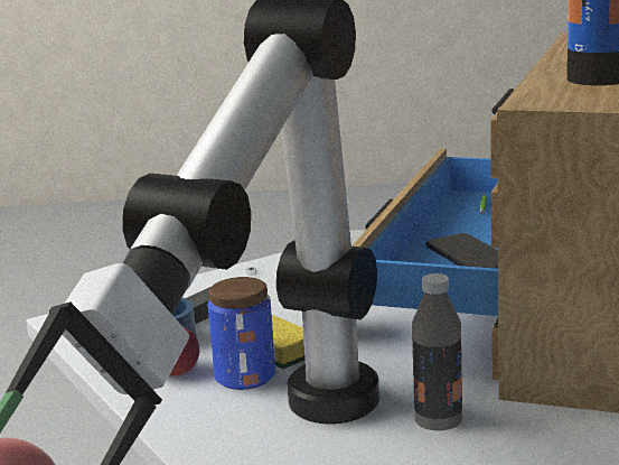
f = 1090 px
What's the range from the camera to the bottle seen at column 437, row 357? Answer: 4 ft
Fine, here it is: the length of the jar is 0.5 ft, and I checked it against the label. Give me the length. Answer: 0.5 ft
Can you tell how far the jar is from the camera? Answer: 4.8 ft
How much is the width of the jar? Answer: 0.3 ft
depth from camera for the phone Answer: 5.3 ft
